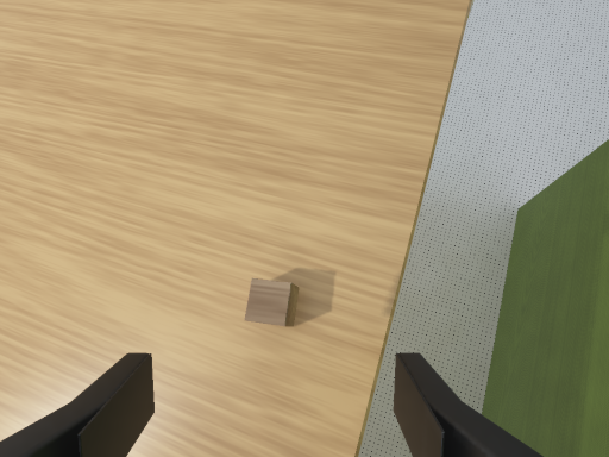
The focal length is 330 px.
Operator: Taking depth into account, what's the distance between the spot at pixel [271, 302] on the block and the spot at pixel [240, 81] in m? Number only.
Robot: 0.176
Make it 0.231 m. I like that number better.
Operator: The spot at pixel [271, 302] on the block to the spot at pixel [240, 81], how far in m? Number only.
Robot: 0.176
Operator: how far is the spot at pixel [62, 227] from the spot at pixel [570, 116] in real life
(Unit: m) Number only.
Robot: 1.145
